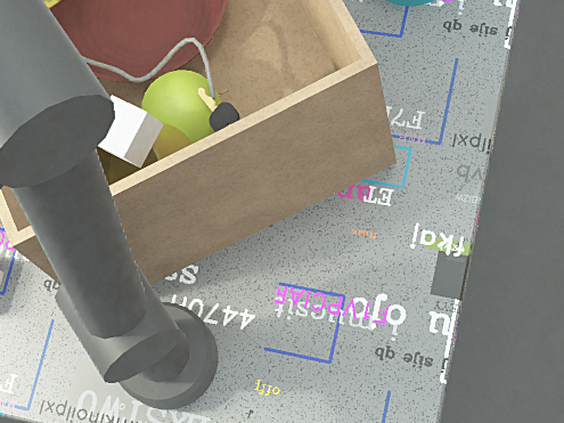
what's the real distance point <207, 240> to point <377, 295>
153 millimetres
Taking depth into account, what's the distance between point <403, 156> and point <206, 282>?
207 millimetres
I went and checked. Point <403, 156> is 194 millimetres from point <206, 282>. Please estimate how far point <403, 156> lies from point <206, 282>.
194 millimetres
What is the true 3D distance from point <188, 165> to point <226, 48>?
260 millimetres
